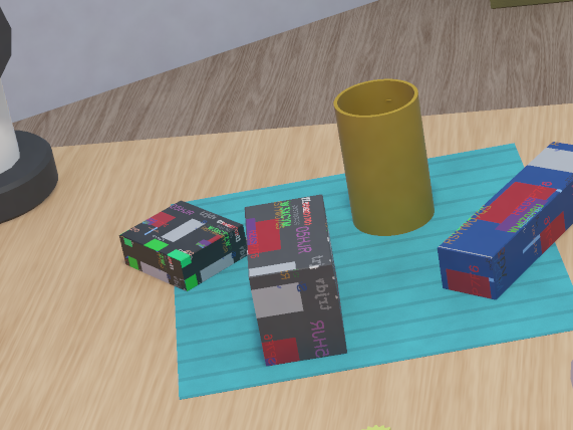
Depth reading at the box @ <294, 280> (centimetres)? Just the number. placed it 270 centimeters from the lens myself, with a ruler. 270
